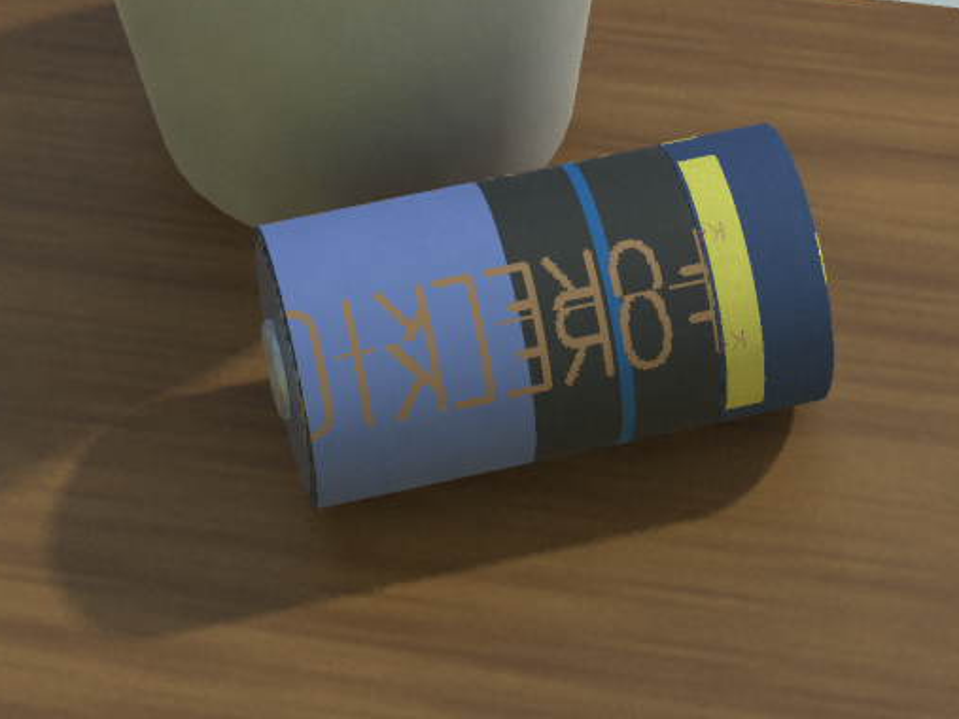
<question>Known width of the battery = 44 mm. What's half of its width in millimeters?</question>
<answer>22 mm</answer>
